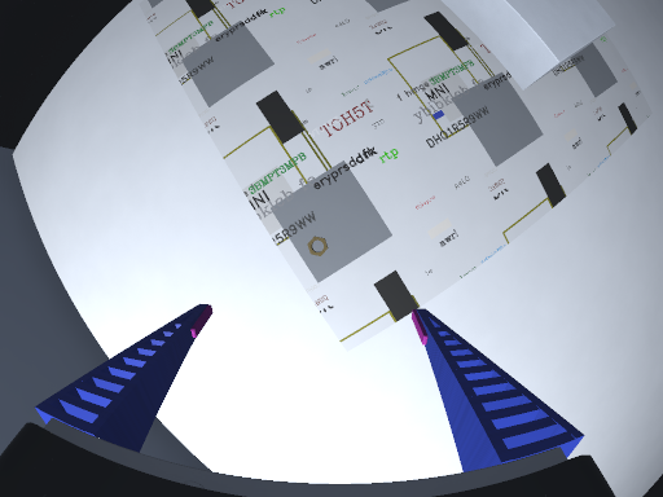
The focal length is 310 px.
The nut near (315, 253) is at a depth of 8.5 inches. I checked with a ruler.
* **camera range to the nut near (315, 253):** 8.5 inches
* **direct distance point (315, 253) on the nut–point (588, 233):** 9.9 inches
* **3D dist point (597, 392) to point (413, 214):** 11.8 inches
